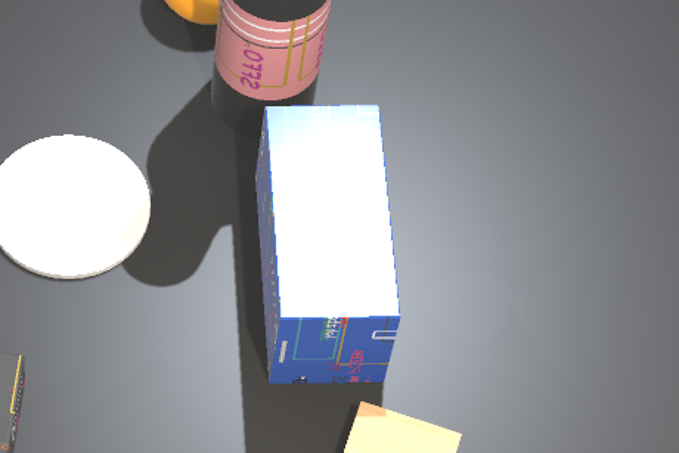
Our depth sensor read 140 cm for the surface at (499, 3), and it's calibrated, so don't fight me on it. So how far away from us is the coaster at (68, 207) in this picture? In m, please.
1.29
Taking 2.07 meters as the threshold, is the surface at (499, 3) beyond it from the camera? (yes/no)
No.
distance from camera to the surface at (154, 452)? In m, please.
1.23
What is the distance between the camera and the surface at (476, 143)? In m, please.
1.35
